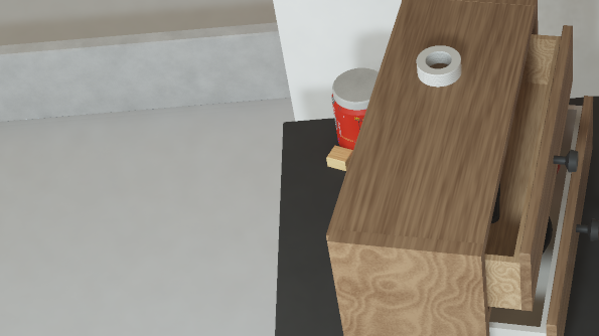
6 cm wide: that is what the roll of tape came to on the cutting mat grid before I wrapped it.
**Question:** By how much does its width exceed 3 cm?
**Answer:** 3 cm

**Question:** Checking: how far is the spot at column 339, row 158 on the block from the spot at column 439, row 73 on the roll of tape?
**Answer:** about 37 cm

